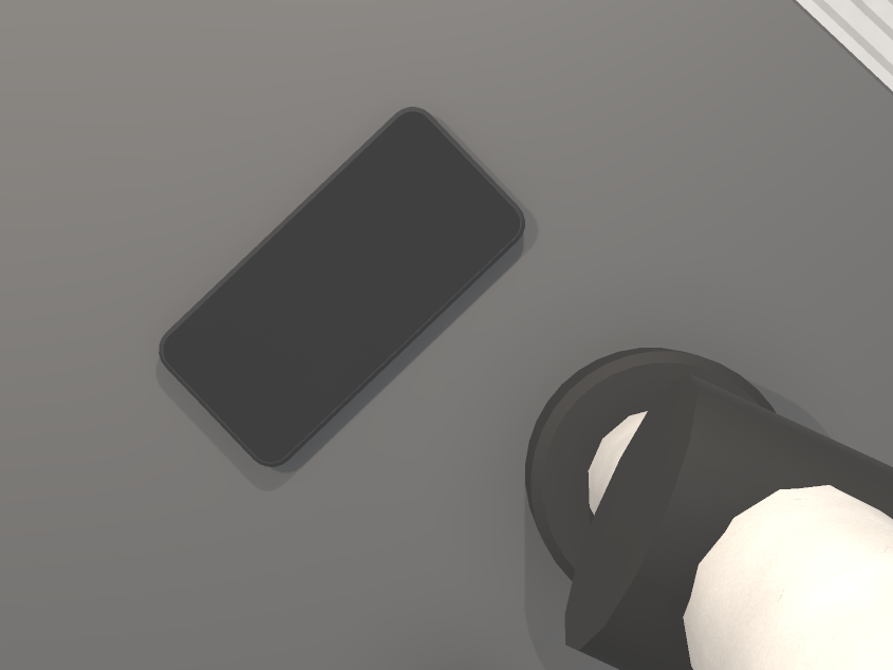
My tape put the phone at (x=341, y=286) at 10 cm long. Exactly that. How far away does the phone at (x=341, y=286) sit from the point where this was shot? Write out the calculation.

True span = 10.0 cm (your figure)
Opposite edges: (209, 413), (473, 160)
Span in the image = √((473 − 209)² + (413 − 160)²) = 366 px
Focal length ≈ 1280 px
Distance from the camera = focal length × true span / span in the image = 1280 × 10.0 / 366 = 35.0 cm
